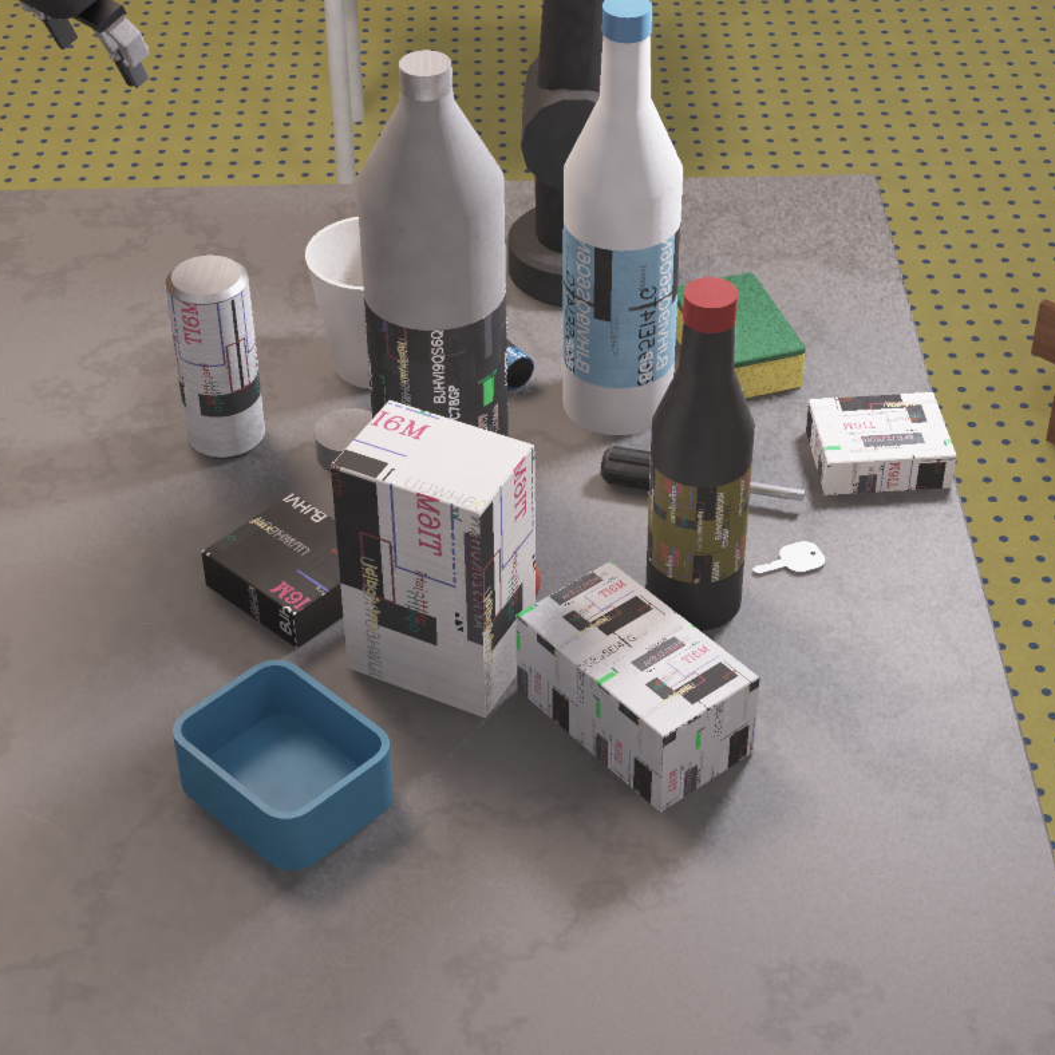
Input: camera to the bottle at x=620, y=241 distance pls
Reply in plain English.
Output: Estimated at 1.39 m.
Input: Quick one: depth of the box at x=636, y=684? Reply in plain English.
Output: Its depth is about 1.22 m.
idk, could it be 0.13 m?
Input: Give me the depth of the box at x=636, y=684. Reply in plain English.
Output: Roughly 1.22 m from the viewpoint.
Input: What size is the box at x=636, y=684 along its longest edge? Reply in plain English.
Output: Probably 0.15 m.
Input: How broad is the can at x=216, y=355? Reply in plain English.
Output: The can at x=216, y=355: about 0.05 m.
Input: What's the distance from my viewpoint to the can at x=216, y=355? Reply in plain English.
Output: 1.42 m.
